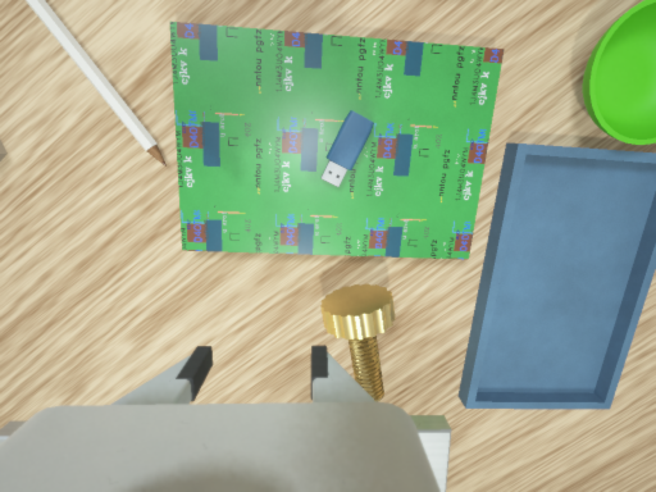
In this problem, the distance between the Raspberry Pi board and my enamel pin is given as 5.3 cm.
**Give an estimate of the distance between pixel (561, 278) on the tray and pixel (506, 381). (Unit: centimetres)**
Around 9.2 cm.

